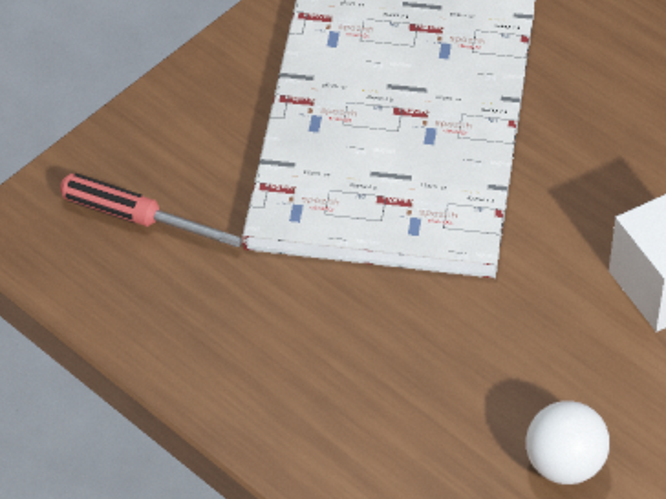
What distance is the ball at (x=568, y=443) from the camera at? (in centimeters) 110.3 cm
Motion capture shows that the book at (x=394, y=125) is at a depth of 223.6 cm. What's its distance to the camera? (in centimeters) 223.6 cm
